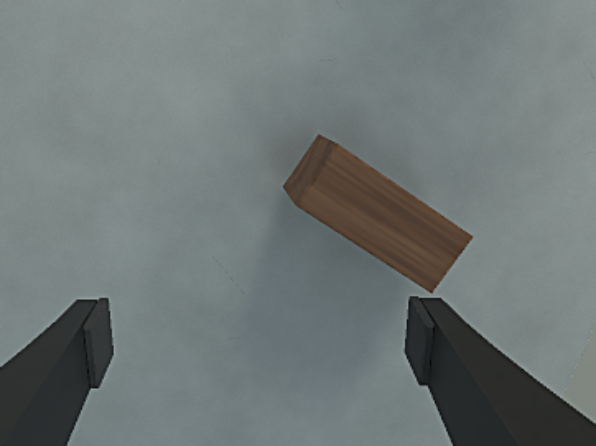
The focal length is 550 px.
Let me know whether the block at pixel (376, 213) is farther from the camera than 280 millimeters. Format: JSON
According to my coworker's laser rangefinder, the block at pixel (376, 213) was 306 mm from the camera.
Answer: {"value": true}
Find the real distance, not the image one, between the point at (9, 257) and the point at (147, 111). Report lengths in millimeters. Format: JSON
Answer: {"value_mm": 126}
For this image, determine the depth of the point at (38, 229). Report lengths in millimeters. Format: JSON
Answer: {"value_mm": 333}
